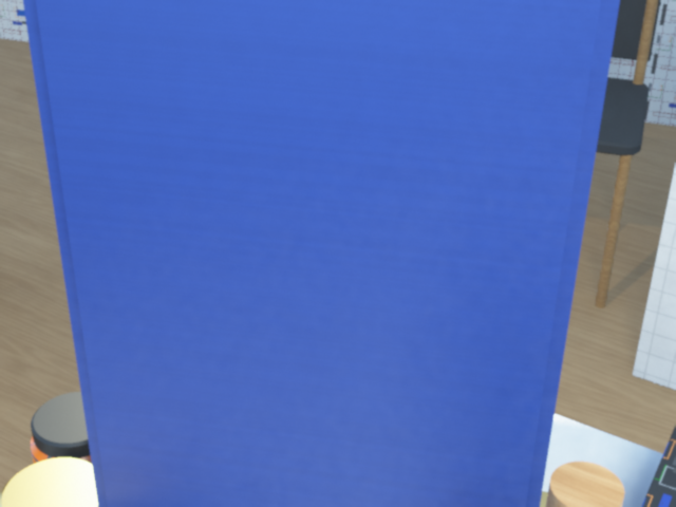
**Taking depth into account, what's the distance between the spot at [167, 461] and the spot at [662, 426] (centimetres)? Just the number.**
186.3

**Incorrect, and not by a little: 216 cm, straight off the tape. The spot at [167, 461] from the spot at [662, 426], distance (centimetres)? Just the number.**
216

